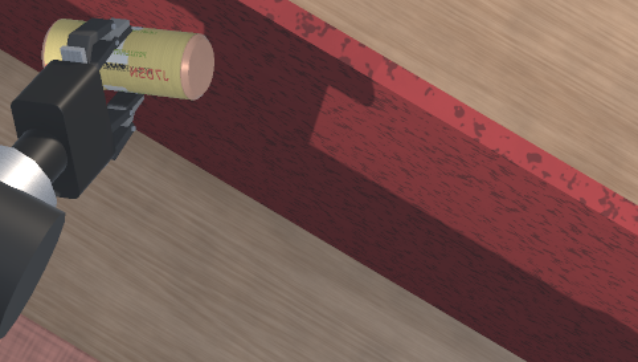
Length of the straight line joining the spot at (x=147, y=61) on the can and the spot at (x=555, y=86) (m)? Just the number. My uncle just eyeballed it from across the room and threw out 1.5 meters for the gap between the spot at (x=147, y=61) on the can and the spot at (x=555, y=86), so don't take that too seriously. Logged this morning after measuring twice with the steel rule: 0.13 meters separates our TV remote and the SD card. 1.2
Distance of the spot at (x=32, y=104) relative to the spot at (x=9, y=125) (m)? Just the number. 1.2
